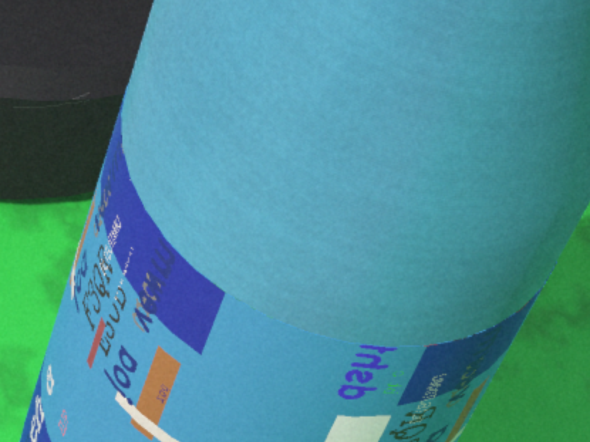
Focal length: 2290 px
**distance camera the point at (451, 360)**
28.7 centimetres

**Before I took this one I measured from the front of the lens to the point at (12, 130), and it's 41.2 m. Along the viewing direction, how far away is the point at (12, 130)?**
It looks closer to 41.2 centimetres, so I'd double-check that 41.2 m.

